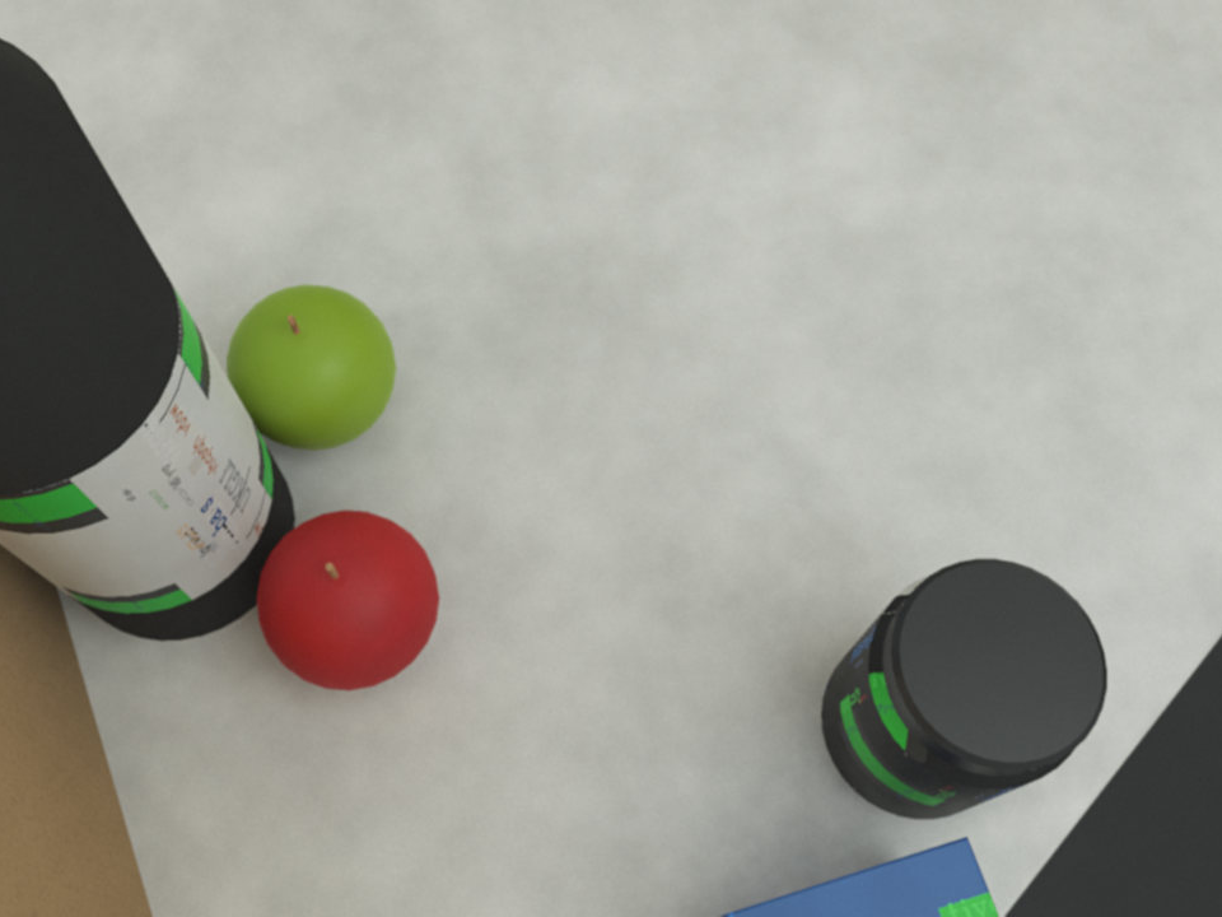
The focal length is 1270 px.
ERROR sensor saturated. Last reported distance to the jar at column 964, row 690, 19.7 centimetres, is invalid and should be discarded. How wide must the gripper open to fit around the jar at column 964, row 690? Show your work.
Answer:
Distance from the camera ≈ 37.1 cm
Opposite edges: (915, 581), (1006, 792)
Apparent span = √((1006 − 915)² + (792 − 581)²) = 230 px
Actual span = distance from the camera × apparent span ÷ focal length = 37.1 × 230 ÷ 1270 = 6.7 cm
